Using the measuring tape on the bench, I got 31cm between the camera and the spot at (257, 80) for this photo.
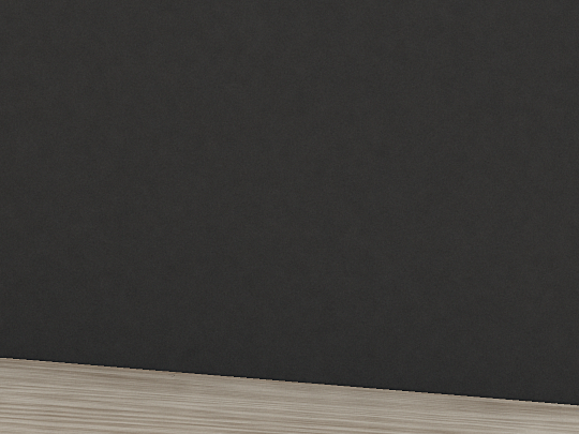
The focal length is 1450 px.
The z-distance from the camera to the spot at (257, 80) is 31cm.
